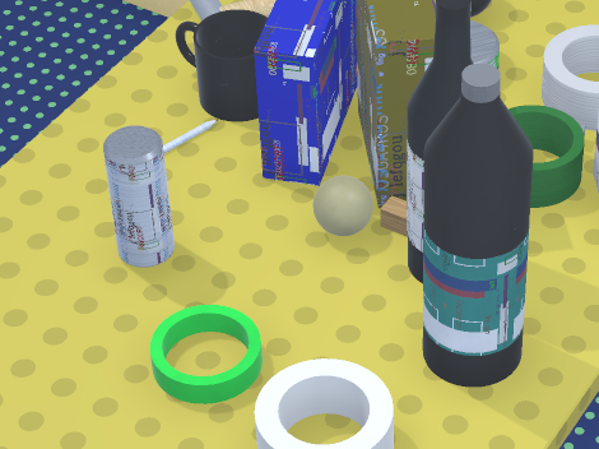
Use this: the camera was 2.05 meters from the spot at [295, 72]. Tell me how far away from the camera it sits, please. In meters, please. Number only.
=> 2.05
